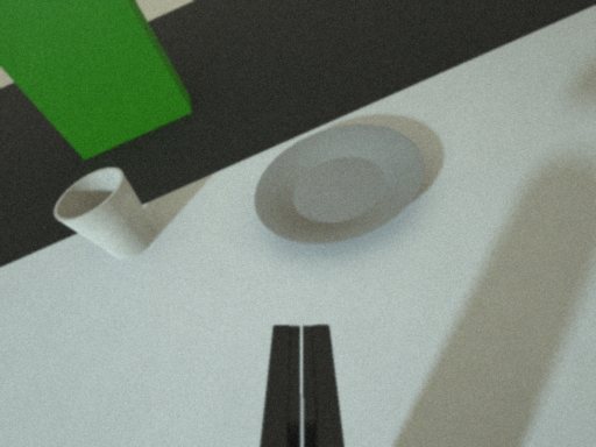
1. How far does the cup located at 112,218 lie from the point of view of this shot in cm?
36.3
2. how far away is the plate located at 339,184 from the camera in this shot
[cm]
37.7
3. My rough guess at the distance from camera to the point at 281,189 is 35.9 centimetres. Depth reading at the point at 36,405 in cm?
31.6
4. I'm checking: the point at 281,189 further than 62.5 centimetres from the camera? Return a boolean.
False
